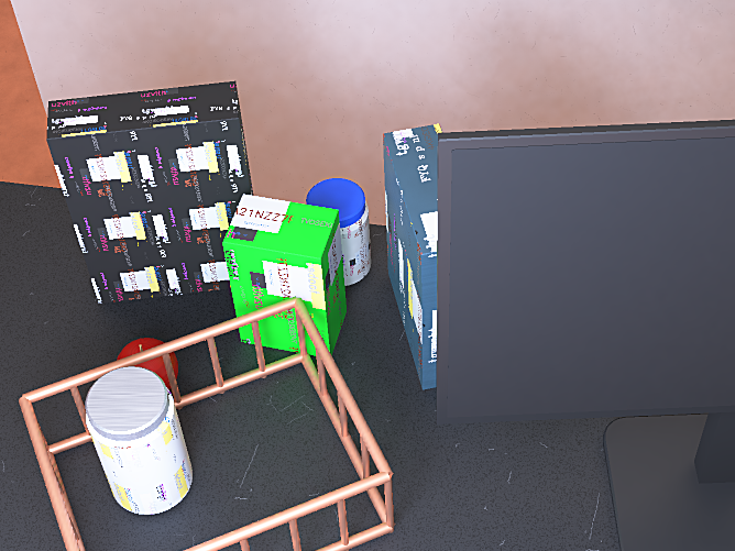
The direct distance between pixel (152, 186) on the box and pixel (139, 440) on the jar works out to 270 mm.
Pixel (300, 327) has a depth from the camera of 1302 mm.
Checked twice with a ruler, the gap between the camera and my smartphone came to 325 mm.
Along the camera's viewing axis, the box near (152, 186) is 1282 mm out.
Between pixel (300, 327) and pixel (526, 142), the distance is 493 mm.
